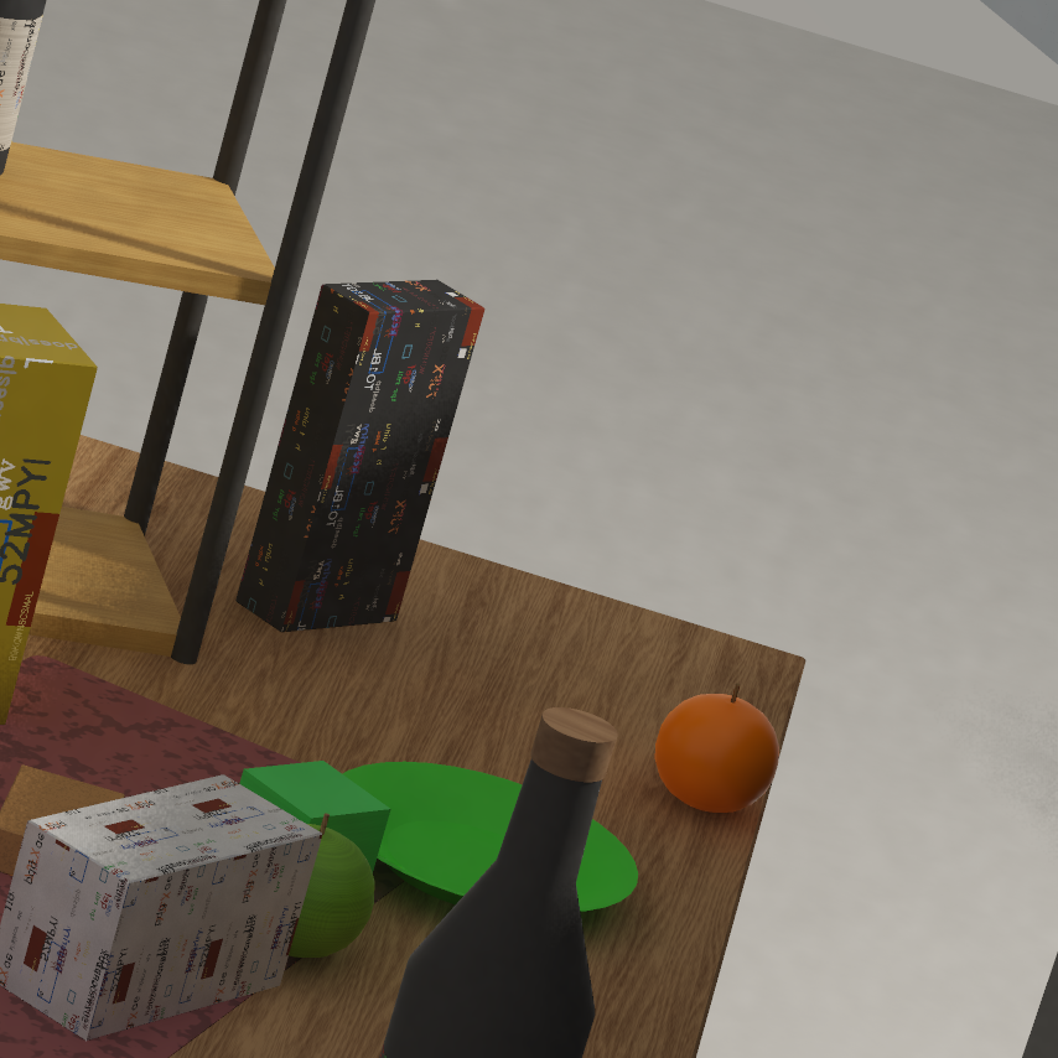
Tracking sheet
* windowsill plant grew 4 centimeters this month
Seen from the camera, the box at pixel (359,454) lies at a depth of 295 centimeters.
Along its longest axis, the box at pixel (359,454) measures 19 centimeters.
